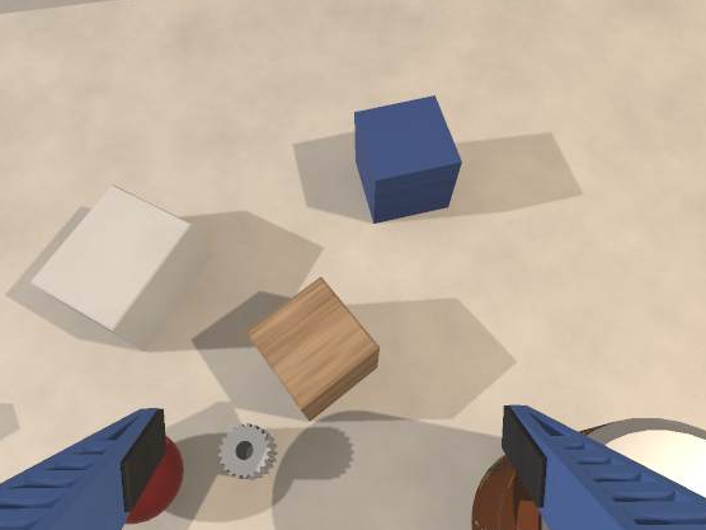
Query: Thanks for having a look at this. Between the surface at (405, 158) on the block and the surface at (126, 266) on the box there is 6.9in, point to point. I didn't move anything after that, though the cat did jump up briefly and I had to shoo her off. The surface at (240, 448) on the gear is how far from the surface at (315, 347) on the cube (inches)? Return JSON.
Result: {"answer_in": 2.8}
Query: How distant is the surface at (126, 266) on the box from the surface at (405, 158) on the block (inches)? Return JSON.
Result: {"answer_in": 6.9}
